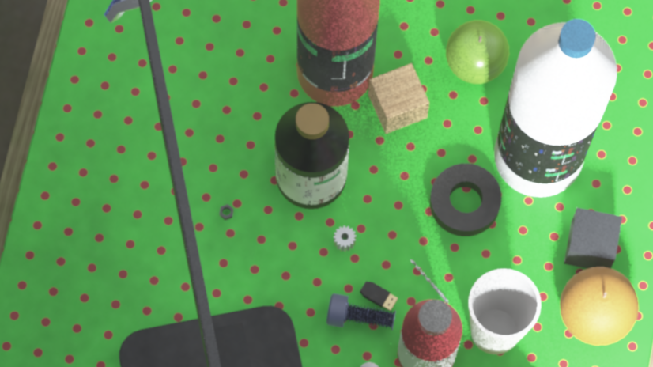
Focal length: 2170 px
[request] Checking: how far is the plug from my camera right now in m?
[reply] The plug has a depth from the camera of 2.09 meters.
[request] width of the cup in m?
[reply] The physical width of the cup comes out to 0.07 meters.
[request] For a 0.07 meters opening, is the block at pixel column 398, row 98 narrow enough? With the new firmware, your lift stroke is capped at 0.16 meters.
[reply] yes
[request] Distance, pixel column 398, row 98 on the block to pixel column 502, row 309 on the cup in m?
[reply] Measured in 3D, the distance from pixel column 398, row 98 on the block to pixel column 502, row 309 on the cup is 0.23 meters.
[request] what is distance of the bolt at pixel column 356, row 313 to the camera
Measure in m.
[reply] Seen from the camera, the bolt at pixel column 356, row 313 lies at a depth of 2.07 meters.
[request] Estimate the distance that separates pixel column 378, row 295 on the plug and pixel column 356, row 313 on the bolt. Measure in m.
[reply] Straight-line distance, pixel column 378, row 295 on the plug to pixel column 356, row 313 on the bolt: 0.03 meters.
